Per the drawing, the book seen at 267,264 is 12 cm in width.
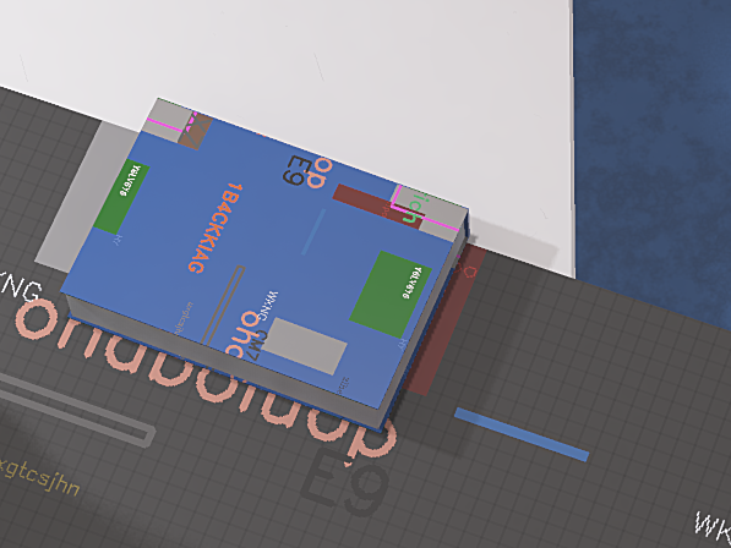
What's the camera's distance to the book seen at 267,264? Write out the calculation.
Actual span = 12.0 cm (from the question)
Edge pixels: (223, 375), (306, 150)
Span in the image = sqrt((306 - 223)^2 + (375 - 150)^2) = 240 px
Focal length: about 3380 px
Depth = focal length * actual span / span in the image = 3380 * 12.0 / 240 = 169.0 cm
